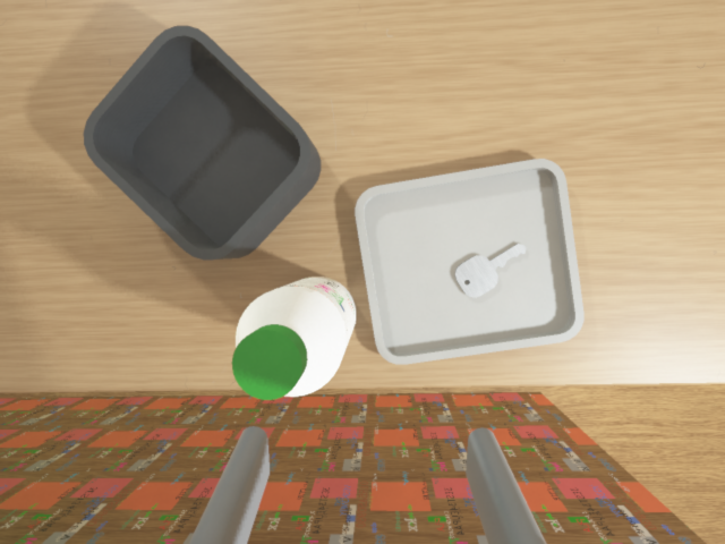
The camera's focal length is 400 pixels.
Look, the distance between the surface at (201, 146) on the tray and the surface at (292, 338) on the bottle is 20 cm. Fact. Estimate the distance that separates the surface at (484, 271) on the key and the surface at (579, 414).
118.2 cm
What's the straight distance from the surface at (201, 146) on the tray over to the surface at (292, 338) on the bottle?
20 cm
